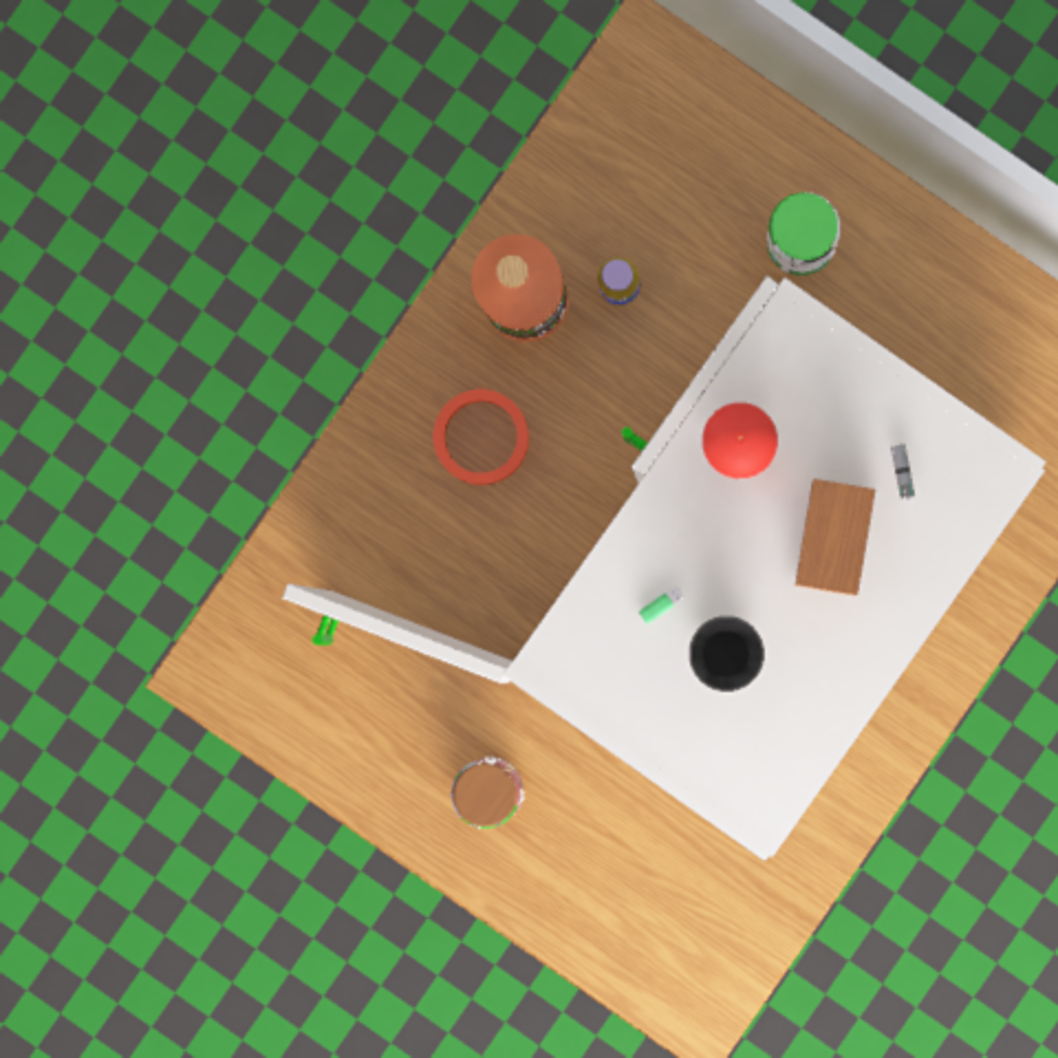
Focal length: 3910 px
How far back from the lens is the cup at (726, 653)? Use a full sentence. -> Measured from the camera, the cup at (726, 653) is 3.63 m away.
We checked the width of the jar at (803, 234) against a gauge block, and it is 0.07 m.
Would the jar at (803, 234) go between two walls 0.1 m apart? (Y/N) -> Y.
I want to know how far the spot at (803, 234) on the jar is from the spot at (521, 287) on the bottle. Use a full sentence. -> The 3D distance between the spot at (803, 234) on the jar and the spot at (521, 287) on the bottle comes to 0.31 m.
